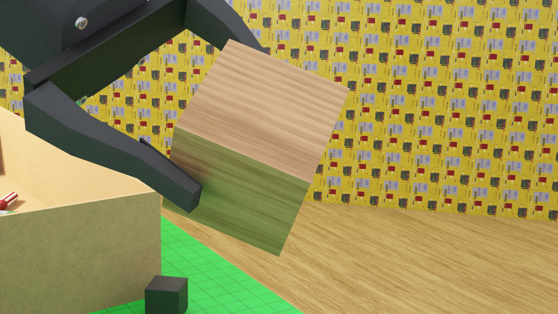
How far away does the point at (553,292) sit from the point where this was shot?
305.9 cm

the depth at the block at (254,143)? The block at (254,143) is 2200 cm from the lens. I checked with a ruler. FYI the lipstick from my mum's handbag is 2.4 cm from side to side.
Roughly 23.1 cm. The 2200 cm figure must have the wrong number or unit.

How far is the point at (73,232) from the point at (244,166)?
51.4 cm

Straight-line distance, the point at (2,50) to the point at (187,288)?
406.5 cm

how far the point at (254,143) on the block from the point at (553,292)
312.9 cm

